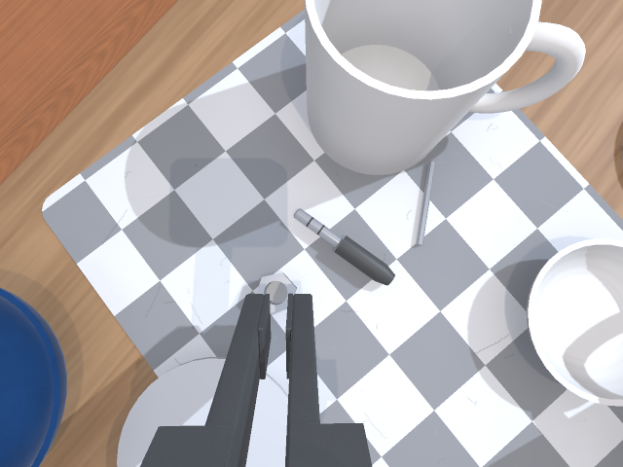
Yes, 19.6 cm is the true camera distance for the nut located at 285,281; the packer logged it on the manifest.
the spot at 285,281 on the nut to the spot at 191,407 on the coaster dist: 8.8 cm
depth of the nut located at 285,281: 19.6 cm
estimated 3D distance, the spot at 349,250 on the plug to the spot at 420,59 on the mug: 13.1 cm
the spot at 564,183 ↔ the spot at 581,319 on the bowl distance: 8.2 cm
